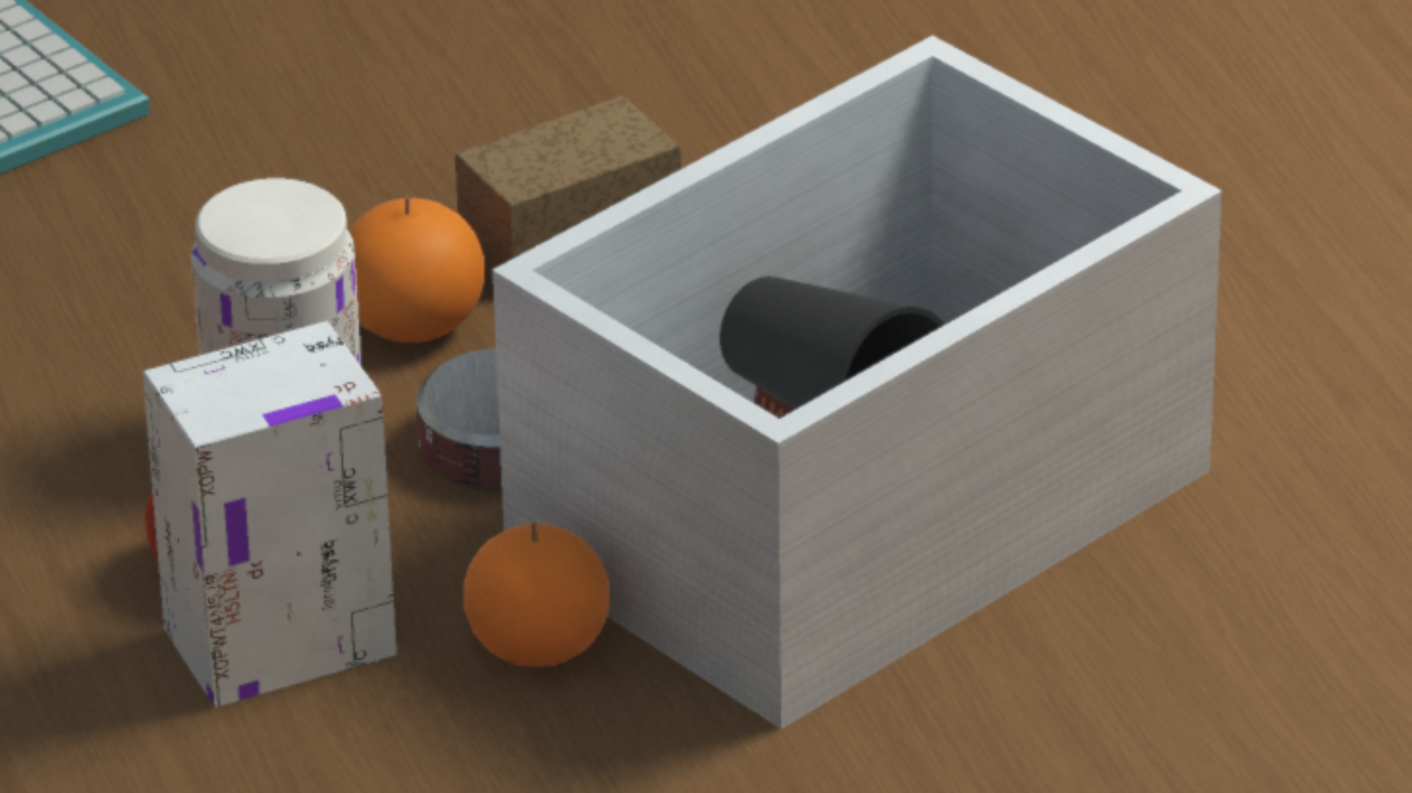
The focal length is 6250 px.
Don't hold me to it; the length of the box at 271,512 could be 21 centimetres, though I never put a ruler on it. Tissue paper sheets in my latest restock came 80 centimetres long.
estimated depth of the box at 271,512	298 centimetres
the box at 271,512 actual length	17 centimetres
